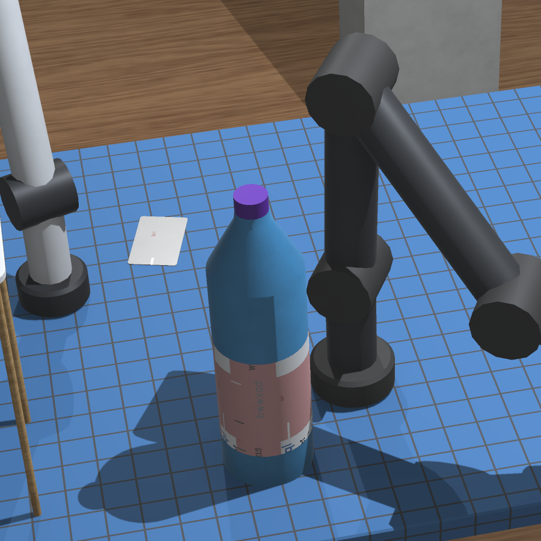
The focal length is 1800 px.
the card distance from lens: 2 m.
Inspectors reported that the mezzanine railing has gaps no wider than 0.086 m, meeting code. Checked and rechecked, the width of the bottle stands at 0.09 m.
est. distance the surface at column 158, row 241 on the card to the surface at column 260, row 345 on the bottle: 0.46 m.
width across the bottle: 0.09 m.
